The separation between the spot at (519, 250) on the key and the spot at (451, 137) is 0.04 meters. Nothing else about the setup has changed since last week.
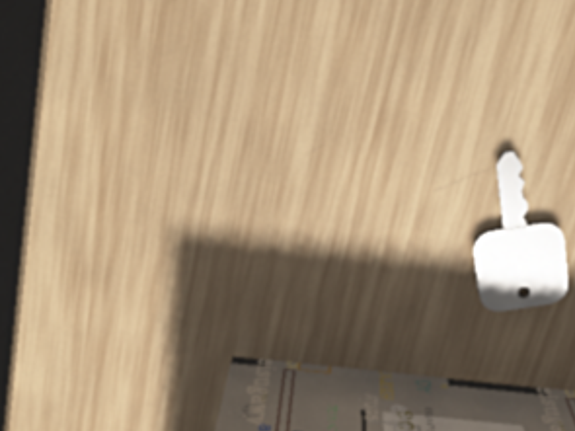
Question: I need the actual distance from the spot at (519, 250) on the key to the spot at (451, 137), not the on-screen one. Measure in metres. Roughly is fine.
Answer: 0.04 meters.

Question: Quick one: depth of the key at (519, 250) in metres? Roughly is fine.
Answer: 0.27 meters.

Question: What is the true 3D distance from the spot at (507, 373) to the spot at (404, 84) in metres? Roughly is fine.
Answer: 0.1 meters.

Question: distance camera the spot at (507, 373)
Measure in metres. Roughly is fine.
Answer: 0.29 meters.

